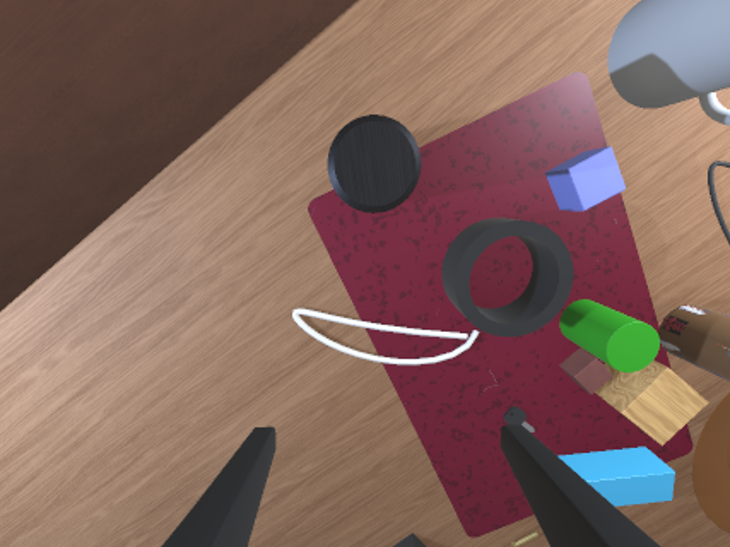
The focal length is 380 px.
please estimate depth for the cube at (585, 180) approx. 31.2 centimetres
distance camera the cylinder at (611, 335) approx. 30.3 centimetres
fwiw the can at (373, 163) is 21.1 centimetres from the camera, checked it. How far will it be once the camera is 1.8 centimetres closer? 19.3 centimetres
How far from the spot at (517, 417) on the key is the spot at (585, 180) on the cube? approx. 24.3 centimetres
